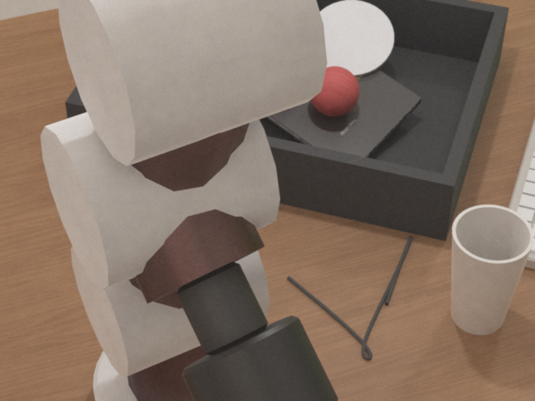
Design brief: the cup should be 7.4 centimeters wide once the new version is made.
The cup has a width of 6.1 centimeters.
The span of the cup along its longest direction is 12.1 centimeters.
